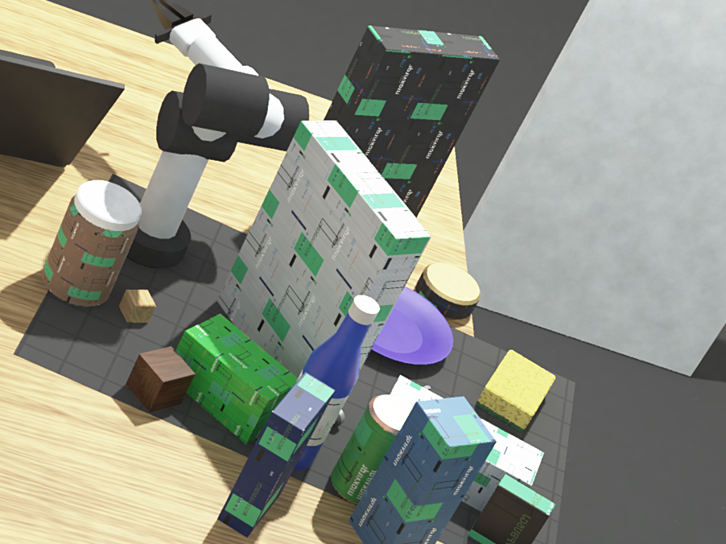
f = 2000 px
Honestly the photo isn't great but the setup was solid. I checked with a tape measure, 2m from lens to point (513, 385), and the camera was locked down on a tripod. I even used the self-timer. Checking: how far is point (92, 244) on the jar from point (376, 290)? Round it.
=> Straight line: 0.3m.
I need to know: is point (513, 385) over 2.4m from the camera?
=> no
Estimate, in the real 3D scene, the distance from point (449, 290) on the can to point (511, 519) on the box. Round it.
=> Straight line: 0.4m.
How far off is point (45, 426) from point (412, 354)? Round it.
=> Straight line: 0.4m.
